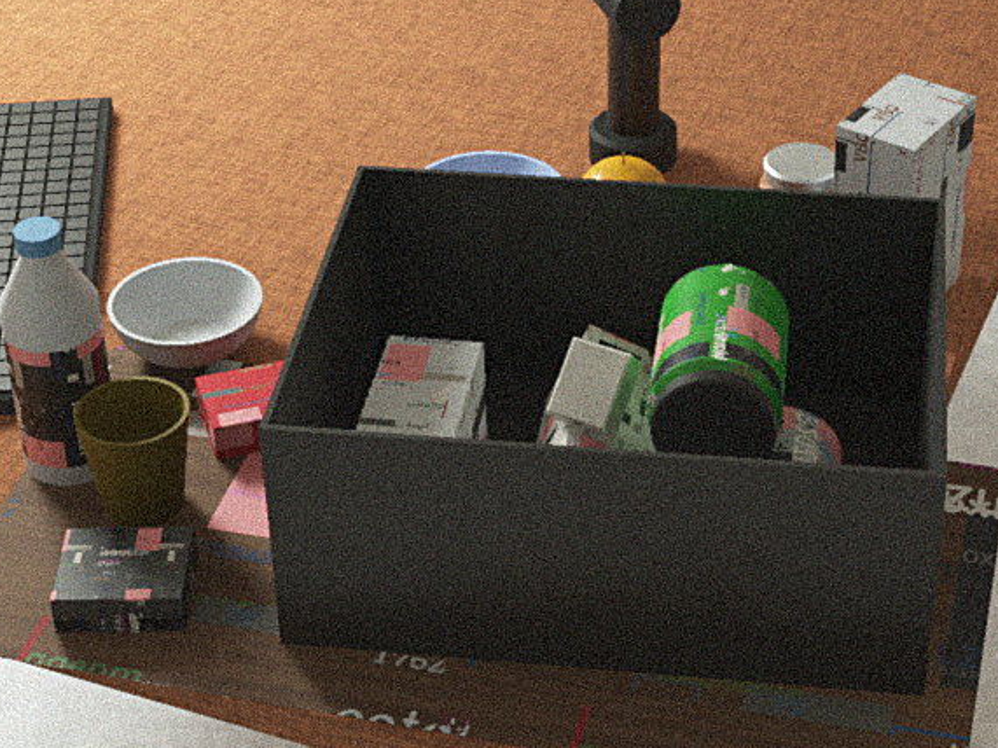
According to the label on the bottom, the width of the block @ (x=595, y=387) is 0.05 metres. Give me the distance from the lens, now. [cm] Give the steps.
Actual span ≈ 5.0 cm, as given
Endpoints: (559, 374), (628, 400)
Span in the image = √((628 − 559)² + (400 − 374)²) = 74 px
Focal length ≈ 2380 px
Distance = focal length × actual span ÷ span in the image = 2380 × 5.0 ÷ 74 = 160.8 cm
